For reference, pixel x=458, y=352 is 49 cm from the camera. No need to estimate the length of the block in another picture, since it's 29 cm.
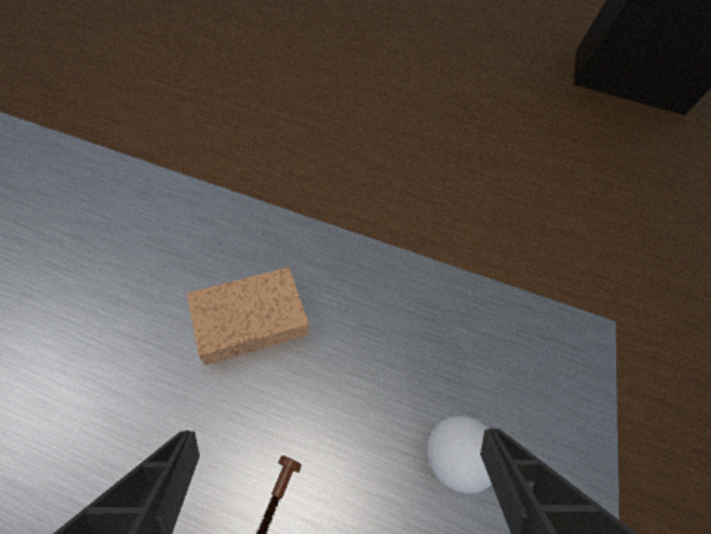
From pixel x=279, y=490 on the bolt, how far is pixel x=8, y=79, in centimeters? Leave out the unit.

252.8

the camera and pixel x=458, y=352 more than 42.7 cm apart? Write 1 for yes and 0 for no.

1

